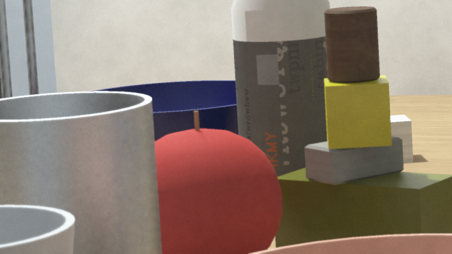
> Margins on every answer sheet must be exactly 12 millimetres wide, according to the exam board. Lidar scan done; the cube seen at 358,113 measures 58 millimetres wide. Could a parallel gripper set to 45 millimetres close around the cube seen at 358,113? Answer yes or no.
no
